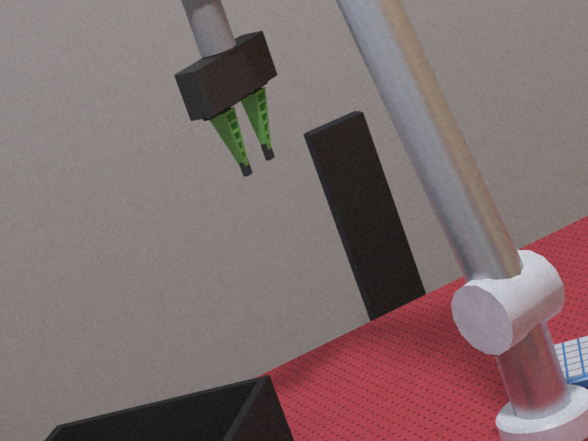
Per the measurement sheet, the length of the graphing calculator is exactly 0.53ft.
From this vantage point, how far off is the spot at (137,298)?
About 13.2ft.
